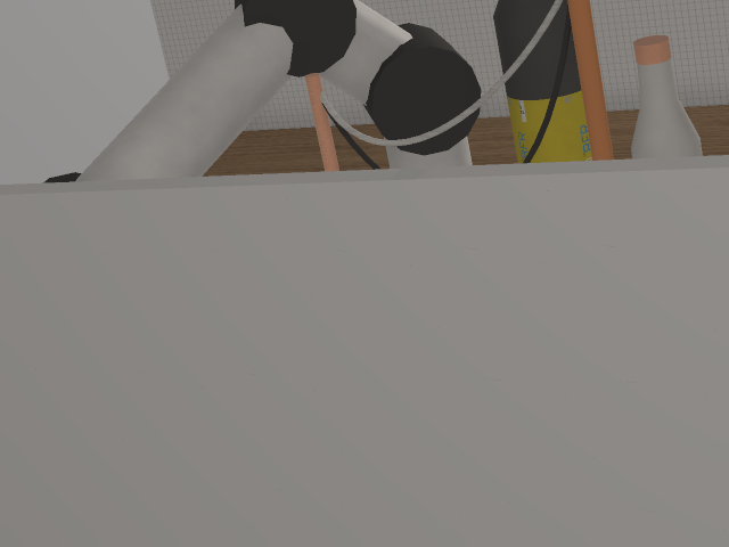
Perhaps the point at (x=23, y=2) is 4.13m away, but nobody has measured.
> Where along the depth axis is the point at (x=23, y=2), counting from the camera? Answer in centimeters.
501.5 cm
